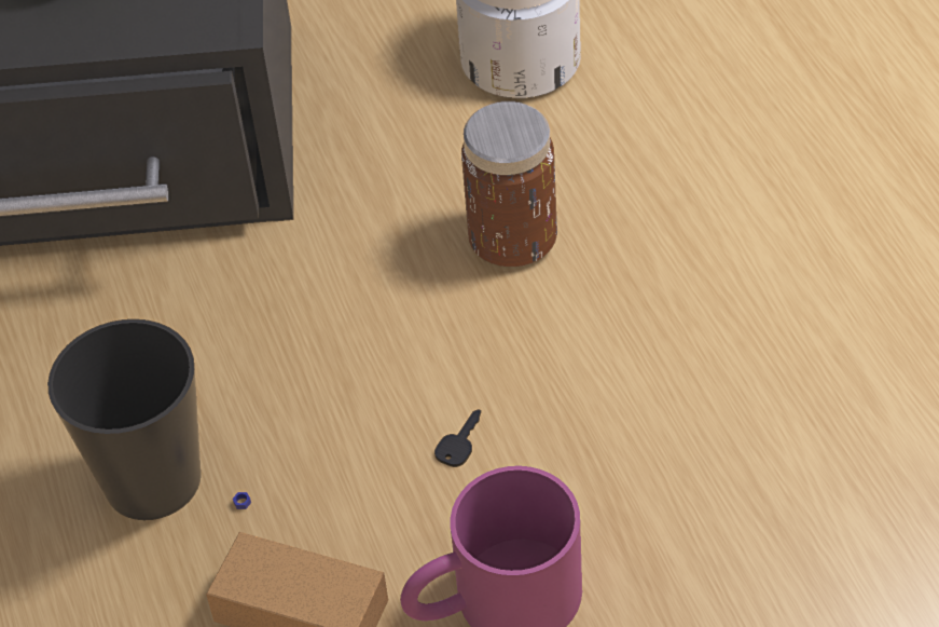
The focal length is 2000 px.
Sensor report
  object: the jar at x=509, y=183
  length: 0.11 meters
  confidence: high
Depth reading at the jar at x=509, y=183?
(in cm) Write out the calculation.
Actual span = 11.0 cm (from the question)
Endpoints: (505, 101), (512, 265)
Span in the image = √((512 - 505)² + (265 - 101)²) = 164 px
Distance = focal length · actual span / span in the image = 2000 · 11.0 / 164 = 134.1 cm
